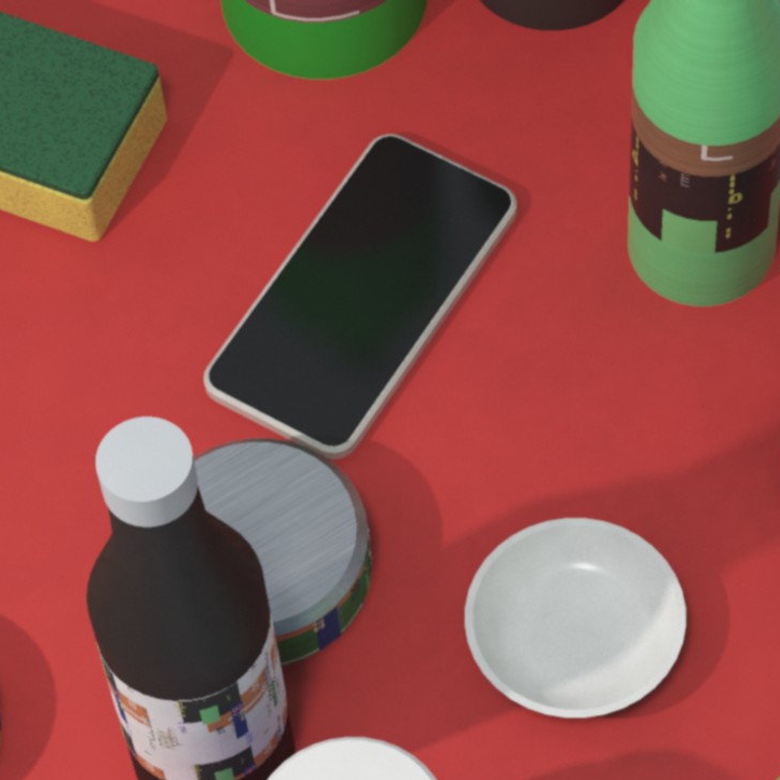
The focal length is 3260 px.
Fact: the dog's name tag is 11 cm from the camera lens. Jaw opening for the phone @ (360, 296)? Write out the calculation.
Depth ≈ 130.2 cm
Endpoints: (294, 248), (428, 341)
Size in the image = sqrt((428 - 294)^2 + (341 - 248)^2) = 163 px
True size = depth * size in the image / focal length = 130.2 * 163 / 3260 = 6.5 cm
